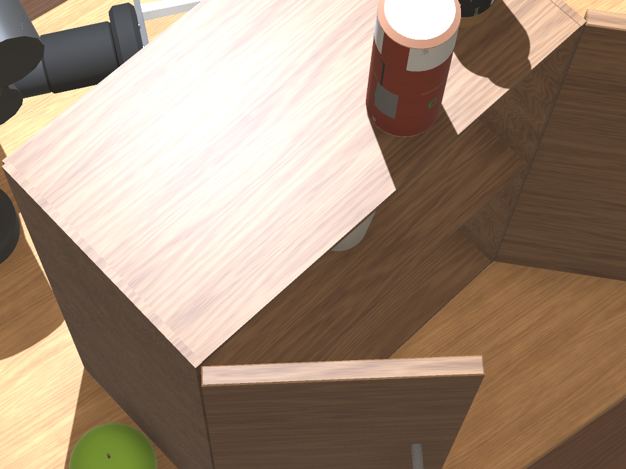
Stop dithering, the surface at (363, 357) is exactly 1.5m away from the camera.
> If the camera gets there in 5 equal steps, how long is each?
0.3m
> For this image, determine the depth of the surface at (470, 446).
1.47m
